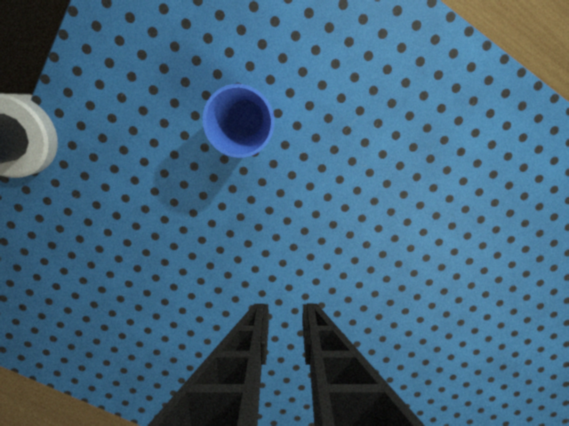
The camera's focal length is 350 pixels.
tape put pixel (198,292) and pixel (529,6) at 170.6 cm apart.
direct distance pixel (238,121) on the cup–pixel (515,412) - 80.2 cm
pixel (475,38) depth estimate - 51.6 cm
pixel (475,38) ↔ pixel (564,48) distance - 138.4 cm
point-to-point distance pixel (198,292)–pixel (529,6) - 170.6 cm
